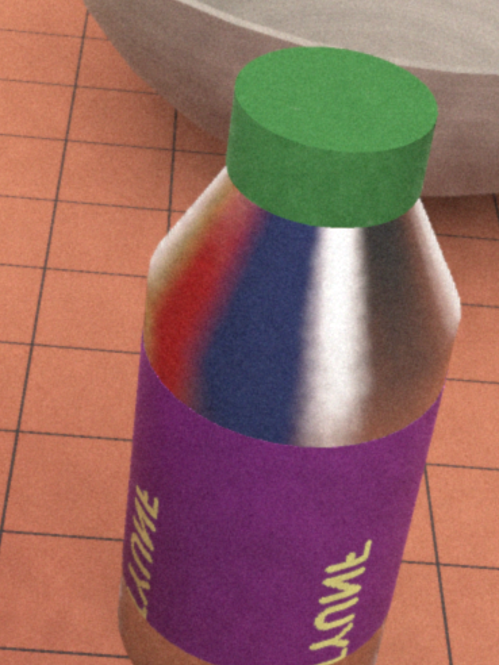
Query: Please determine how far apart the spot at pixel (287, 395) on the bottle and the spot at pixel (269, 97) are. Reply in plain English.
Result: 1.7 inches
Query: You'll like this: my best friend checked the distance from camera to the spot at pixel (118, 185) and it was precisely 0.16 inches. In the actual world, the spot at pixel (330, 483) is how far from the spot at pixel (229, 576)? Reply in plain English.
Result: About 1.1 inches.
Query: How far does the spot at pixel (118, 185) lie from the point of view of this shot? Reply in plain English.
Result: That 0.16 inches doesn't fit this picture. I'd estimate 16.2 inches.
